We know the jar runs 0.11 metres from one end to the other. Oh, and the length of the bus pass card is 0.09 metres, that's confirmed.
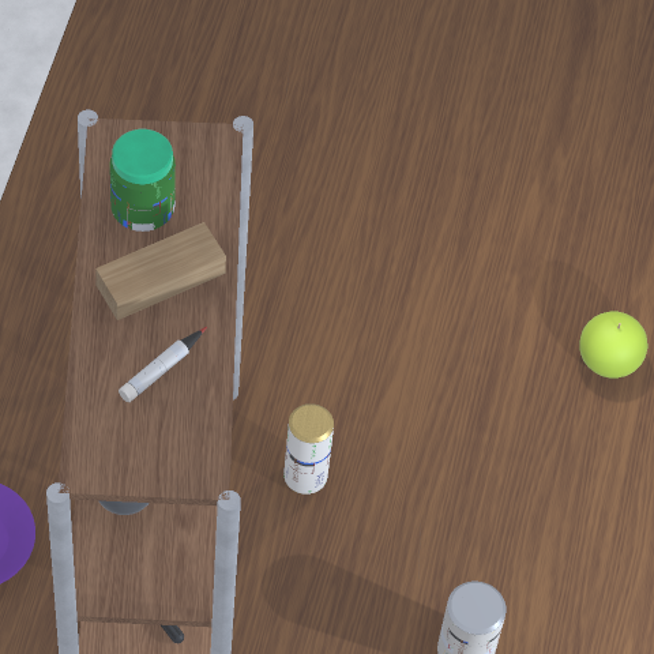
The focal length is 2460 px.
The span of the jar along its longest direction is 0.11 metres.
